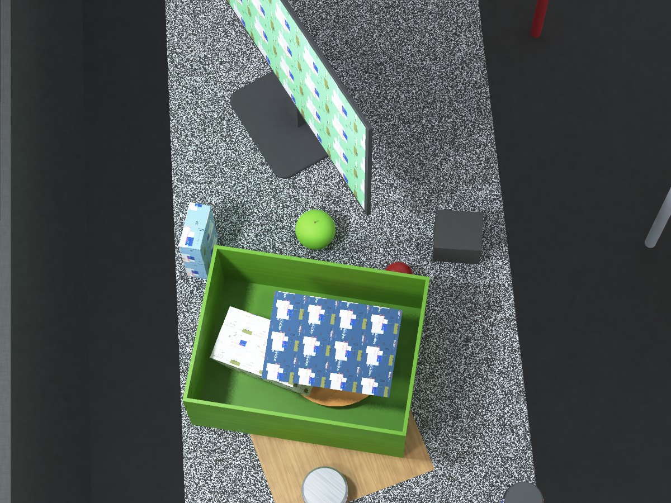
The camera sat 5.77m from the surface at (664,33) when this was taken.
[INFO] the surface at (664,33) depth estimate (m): 5.77
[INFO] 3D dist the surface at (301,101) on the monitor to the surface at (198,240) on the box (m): 0.45
